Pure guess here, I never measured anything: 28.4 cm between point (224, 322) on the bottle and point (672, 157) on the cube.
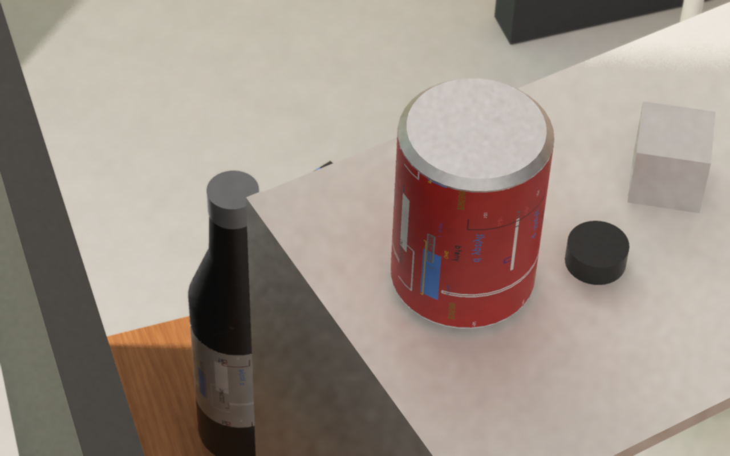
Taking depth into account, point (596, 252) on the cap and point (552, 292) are 3 cm apart.
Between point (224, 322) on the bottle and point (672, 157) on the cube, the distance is 29.8 cm.
